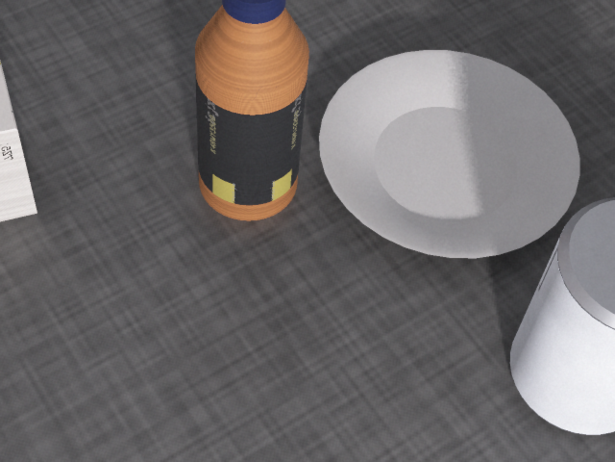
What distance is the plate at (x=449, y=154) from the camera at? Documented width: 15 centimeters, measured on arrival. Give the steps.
True span = 15.0 cm (given)
Opposite edges: (320, 154), (578, 154)
Span in the image = 578 - 320 = 258 px
Focal length ≈ 1140 px
Depth = focal length · true span / span in the image = 1140 · 15.0 / 258 = 66.3 cm
